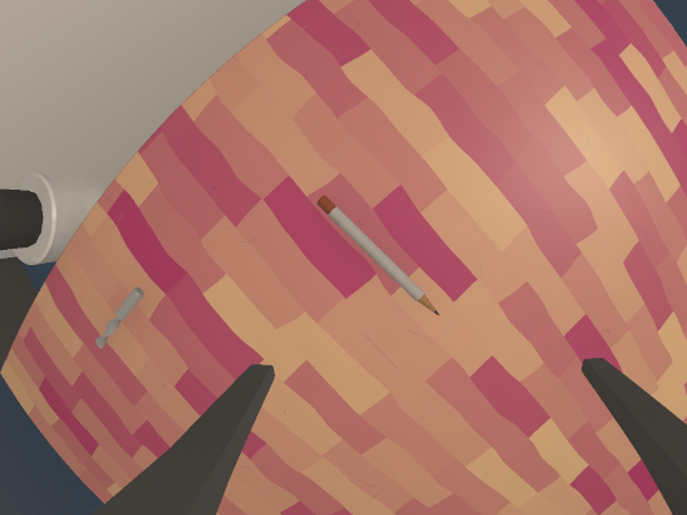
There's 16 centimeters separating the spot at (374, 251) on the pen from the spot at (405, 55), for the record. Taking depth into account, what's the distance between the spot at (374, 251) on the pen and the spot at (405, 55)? 16 centimeters.
